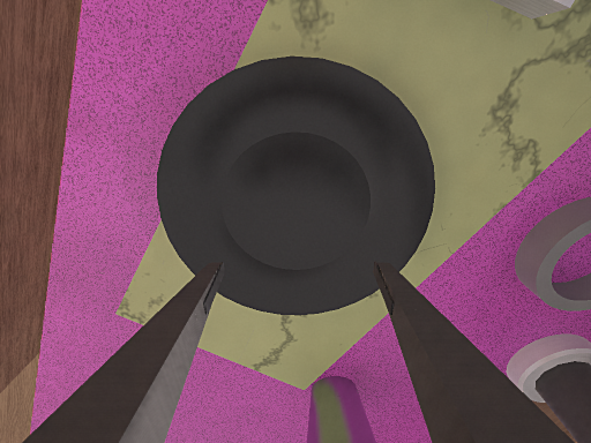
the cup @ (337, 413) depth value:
0.27m
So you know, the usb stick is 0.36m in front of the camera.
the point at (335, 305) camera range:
0.25m
